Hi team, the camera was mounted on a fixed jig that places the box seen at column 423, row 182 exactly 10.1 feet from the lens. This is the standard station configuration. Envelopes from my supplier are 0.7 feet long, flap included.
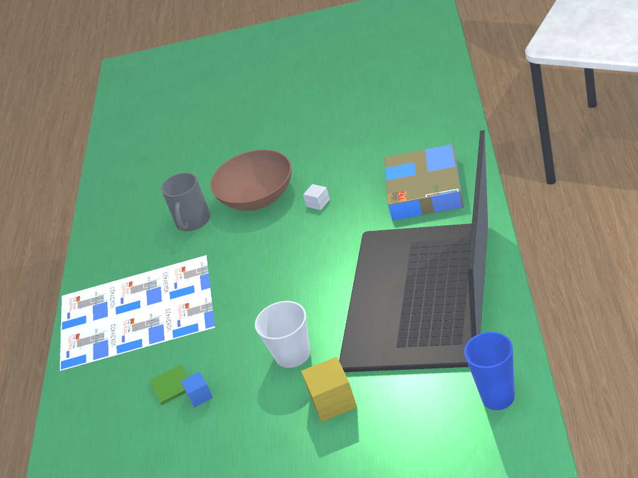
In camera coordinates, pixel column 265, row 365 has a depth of 9.2 feet.
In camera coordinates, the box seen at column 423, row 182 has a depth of 10.1 feet.
